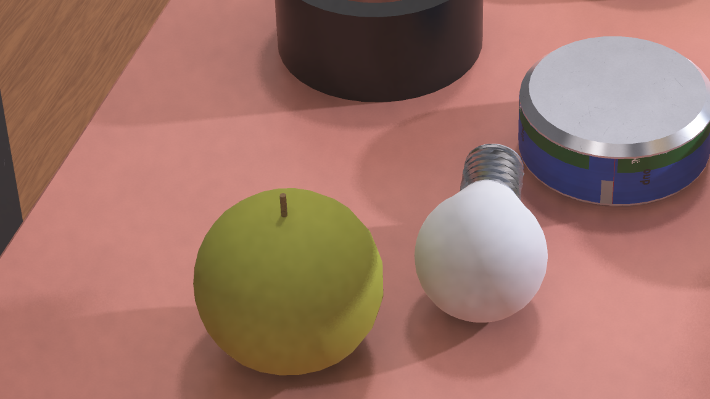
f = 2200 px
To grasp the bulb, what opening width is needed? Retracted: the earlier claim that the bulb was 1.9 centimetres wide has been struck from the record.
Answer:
around 5.1 centimetres
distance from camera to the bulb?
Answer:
around 86.3 centimetres
